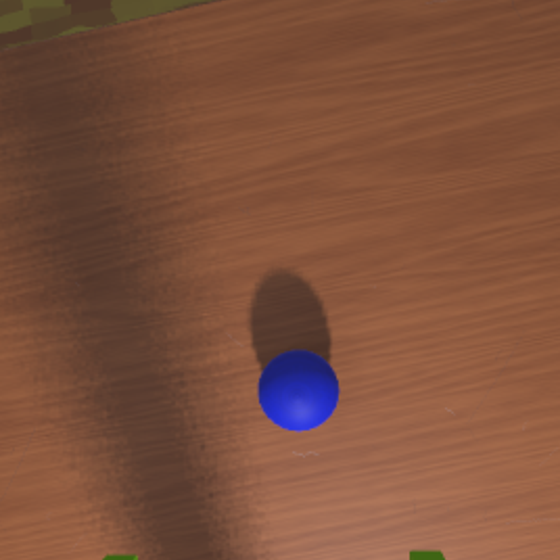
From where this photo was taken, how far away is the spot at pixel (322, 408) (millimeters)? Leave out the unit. 302
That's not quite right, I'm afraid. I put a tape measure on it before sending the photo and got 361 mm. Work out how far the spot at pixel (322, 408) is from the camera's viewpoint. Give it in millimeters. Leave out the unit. 361
